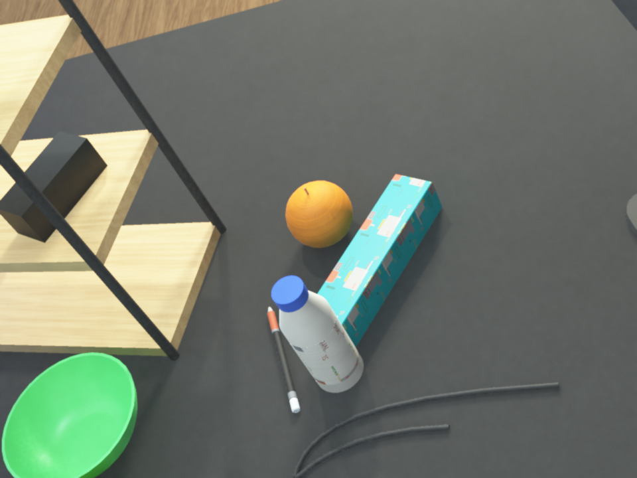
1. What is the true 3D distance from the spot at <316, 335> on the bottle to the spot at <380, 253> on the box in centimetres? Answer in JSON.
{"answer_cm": 13.8}
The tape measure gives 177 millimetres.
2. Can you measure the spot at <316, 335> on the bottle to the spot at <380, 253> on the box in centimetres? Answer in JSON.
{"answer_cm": 17.7}
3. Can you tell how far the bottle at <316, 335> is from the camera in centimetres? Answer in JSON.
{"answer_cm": 109.7}
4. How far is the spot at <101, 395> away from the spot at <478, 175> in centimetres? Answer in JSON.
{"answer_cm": 58.6}
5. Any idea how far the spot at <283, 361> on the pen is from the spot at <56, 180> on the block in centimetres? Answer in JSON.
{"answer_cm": 36.1}
